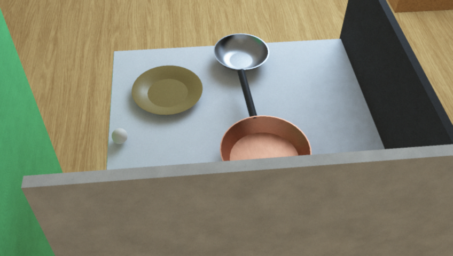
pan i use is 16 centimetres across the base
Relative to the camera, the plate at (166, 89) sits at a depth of 153 centimetres.
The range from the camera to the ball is 136 centimetres.
